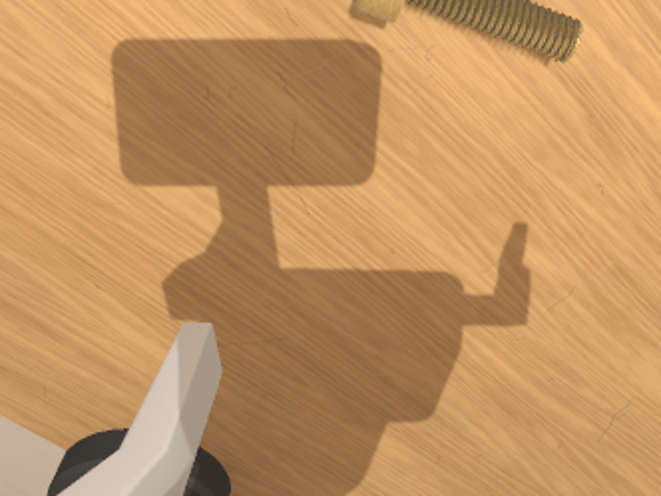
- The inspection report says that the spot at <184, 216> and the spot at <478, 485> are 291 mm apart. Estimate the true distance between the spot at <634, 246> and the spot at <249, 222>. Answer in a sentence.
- It comes to 210 mm.
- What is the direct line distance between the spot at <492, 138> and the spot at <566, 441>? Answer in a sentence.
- I get 248 mm.
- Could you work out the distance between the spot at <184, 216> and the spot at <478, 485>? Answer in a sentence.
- No need to estimate: it's 291 mm.
